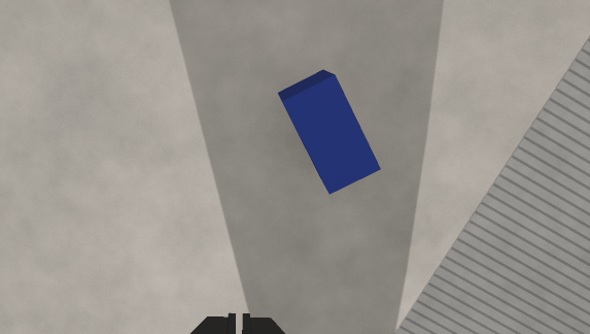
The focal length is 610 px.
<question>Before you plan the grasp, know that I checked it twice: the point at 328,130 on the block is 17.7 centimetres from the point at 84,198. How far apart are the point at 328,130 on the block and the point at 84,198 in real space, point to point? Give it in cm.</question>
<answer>17.7 centimetres</answer>
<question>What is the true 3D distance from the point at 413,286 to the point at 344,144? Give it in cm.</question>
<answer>13.7 centimetres</answer>
